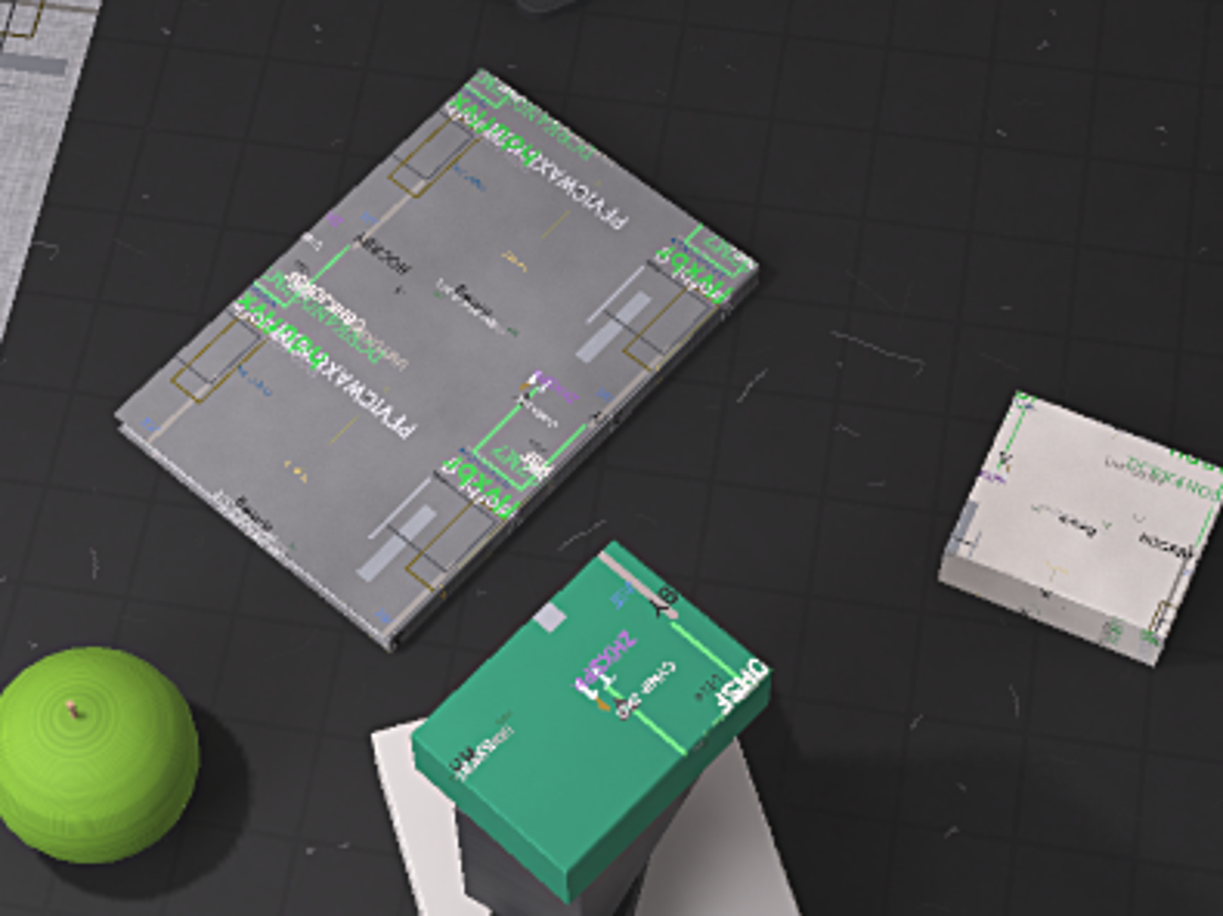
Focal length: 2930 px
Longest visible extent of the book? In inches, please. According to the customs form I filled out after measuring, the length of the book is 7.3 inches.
7.3
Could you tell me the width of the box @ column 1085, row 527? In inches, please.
2.9
